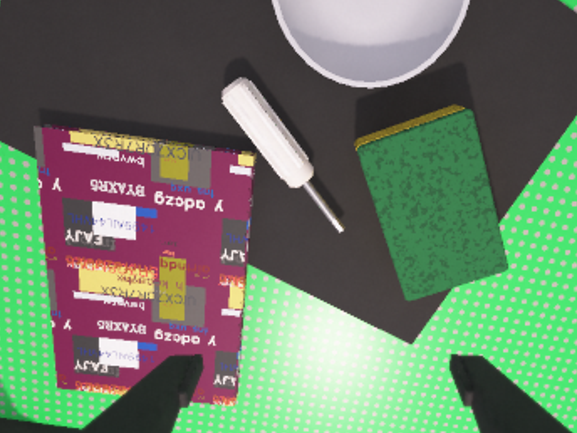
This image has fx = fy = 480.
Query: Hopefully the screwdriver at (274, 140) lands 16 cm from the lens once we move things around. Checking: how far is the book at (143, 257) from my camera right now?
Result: 33.9 cm
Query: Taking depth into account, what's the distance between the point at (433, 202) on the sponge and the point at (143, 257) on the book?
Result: 19.9 cm
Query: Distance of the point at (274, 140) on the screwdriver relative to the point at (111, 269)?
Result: 14.8 cm
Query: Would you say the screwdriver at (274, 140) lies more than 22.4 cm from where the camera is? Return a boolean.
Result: true
